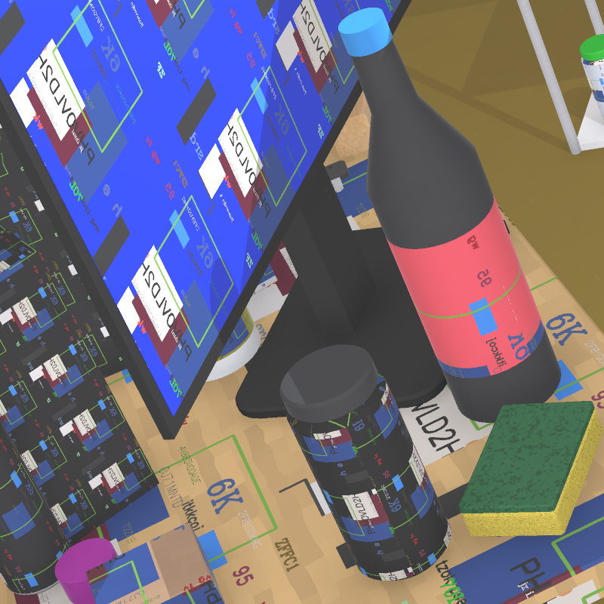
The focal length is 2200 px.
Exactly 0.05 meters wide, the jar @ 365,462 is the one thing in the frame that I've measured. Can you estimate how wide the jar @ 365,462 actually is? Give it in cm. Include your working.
Physical span ≈ 5.0 cm (from the question)
Answer: 5.0 cm
